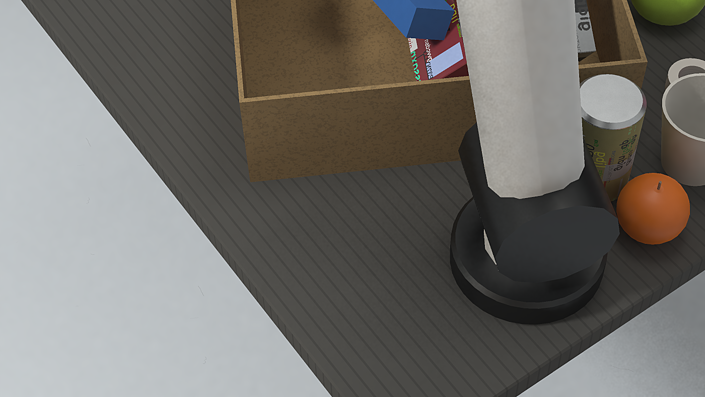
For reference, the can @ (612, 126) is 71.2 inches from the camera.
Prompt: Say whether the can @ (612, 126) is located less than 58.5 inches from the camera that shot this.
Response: no

